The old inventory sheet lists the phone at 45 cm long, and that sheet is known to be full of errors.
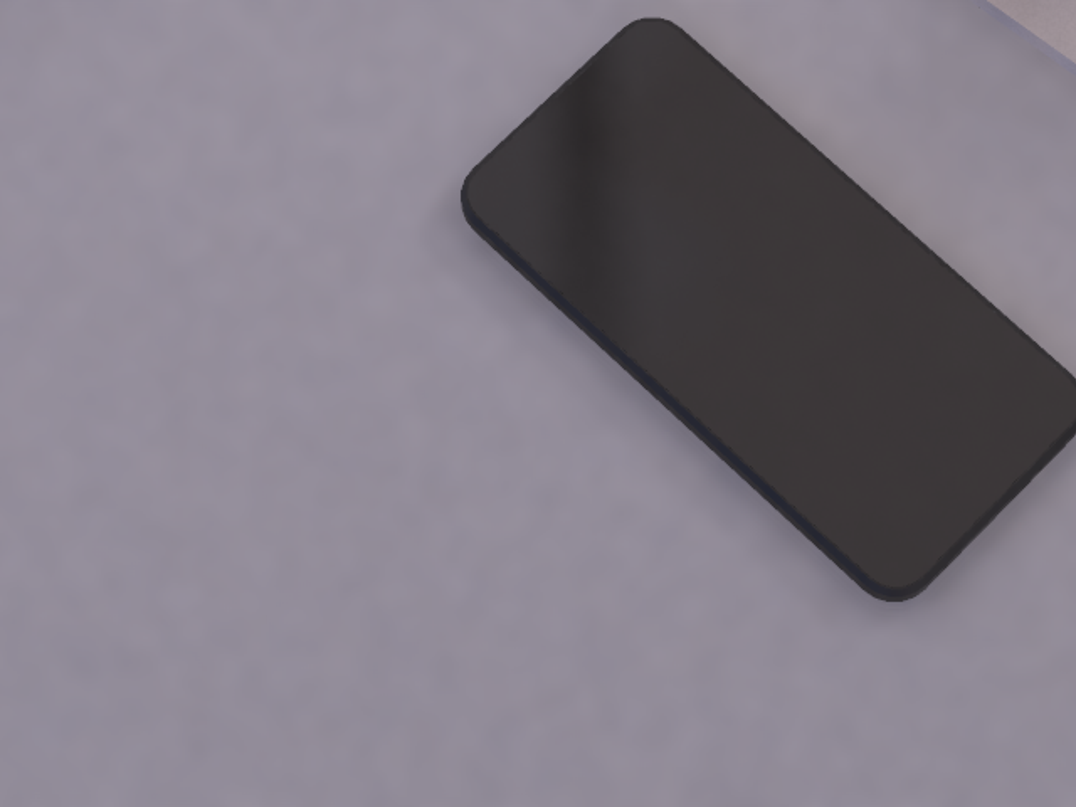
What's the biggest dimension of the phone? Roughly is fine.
About 15 cm.
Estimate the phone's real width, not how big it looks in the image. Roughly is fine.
It's about 8 cm across.
